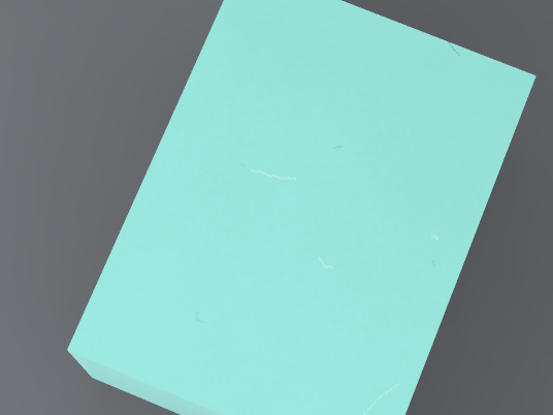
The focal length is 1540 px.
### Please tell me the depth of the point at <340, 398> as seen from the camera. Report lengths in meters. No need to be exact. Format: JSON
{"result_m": 0.22}

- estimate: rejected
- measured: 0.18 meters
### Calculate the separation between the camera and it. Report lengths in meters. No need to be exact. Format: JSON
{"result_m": 0.18}

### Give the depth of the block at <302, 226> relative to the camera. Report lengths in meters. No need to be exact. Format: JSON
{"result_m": 0.18}

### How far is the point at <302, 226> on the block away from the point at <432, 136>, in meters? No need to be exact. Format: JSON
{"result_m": 0.02}

